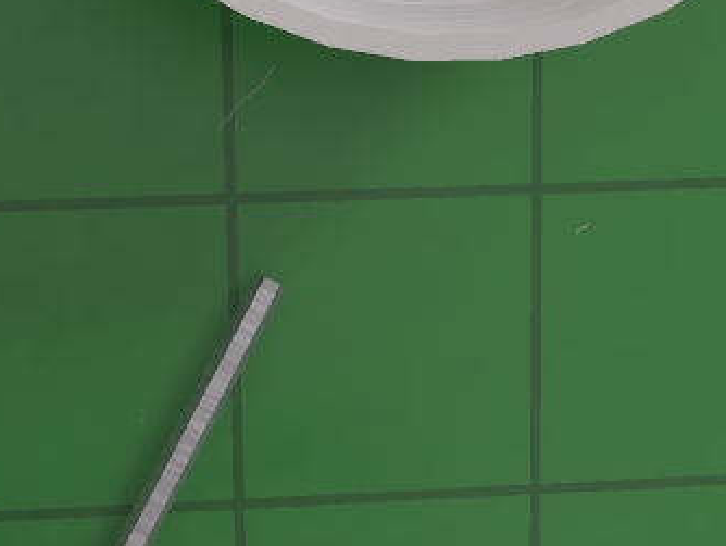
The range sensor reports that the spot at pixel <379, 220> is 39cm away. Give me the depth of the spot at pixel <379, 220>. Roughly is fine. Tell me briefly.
The distance between the lens and the spot at pixel <379, 220> is 39cm.
